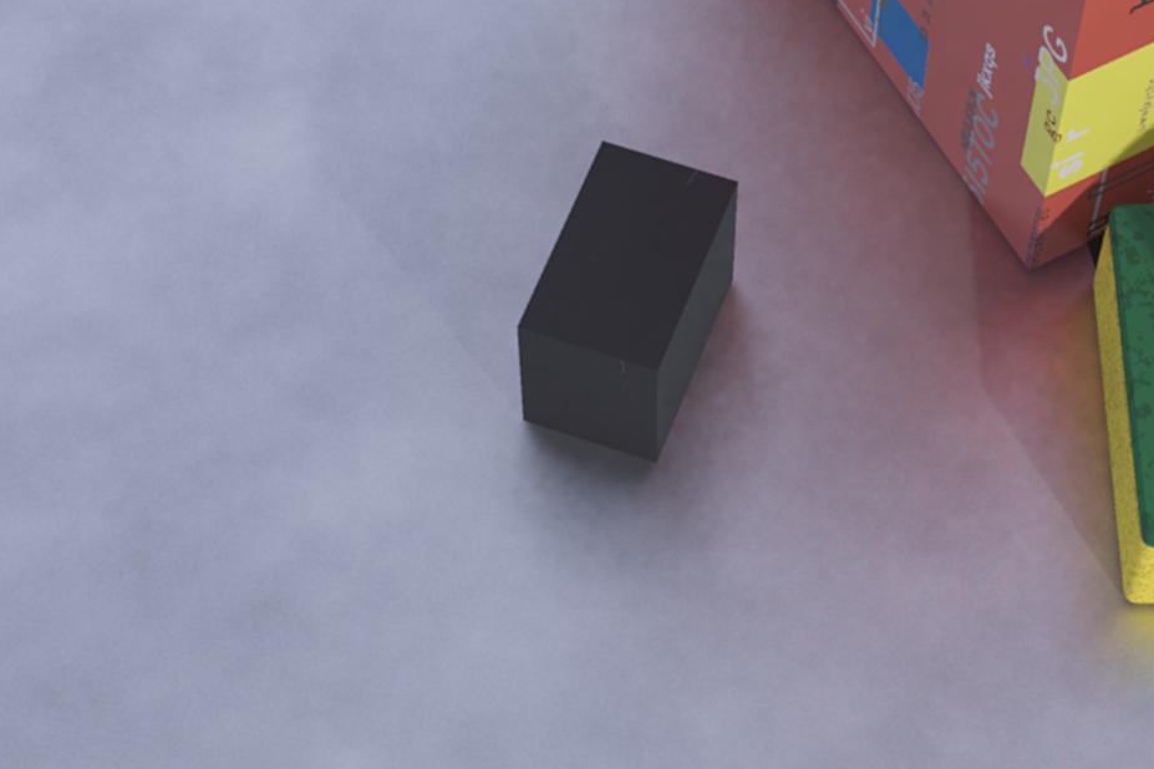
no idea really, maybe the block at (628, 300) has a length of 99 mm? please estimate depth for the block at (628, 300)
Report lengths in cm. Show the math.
True span ≈ 7.7 cm
Opposite edges: (570, 435), (682, 165)
Apparent span = √((682 − 570)² + (435 − 165)²) = 292 px
Focal length ≈ 2960 px
Depth = focal length × true span / apparent span = 2960 × 7.7 / 292 = 78.1 cm
